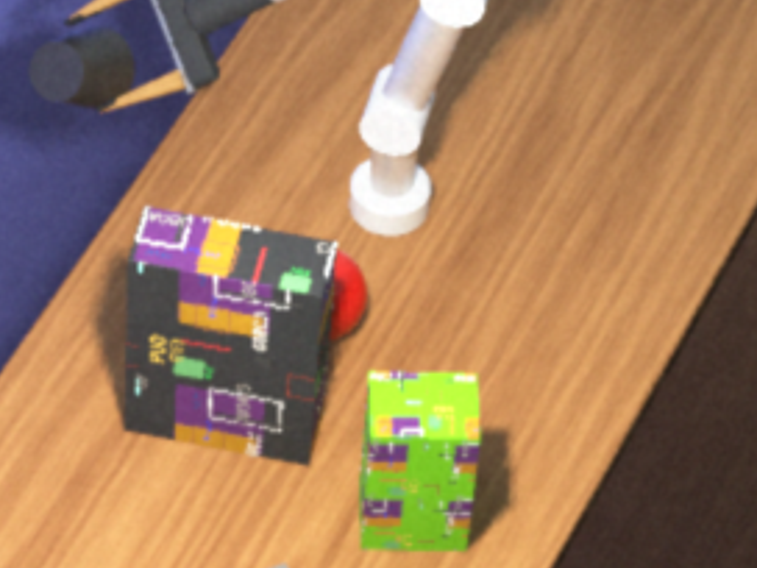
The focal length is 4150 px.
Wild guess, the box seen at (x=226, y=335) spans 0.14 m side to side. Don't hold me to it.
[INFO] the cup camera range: 3.6 m.
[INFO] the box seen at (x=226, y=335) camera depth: 3.38 m.
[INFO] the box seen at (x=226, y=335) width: 0.17 m.
